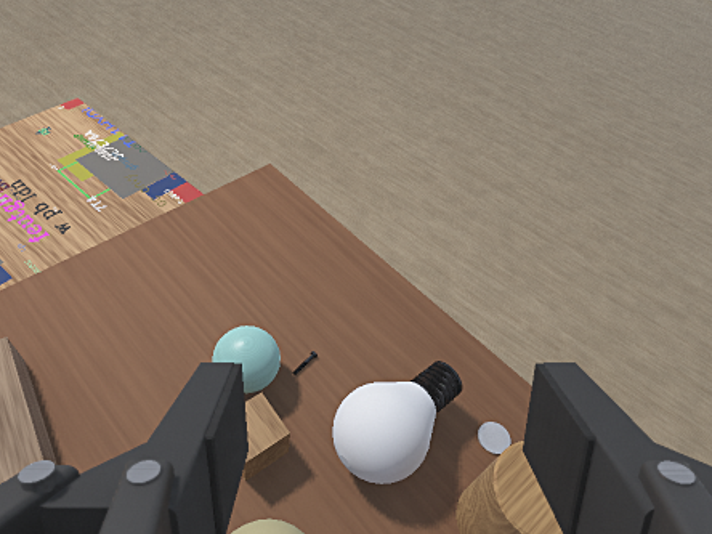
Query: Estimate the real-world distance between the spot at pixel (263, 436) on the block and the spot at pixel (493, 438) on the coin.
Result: About 15.1 centimetres, straight-line.
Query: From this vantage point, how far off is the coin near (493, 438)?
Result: 33.4 centimetres, roughly.
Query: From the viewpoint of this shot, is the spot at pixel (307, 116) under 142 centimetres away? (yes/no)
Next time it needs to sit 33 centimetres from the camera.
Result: no
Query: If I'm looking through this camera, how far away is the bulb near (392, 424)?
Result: Close to 27.4 centimetres.
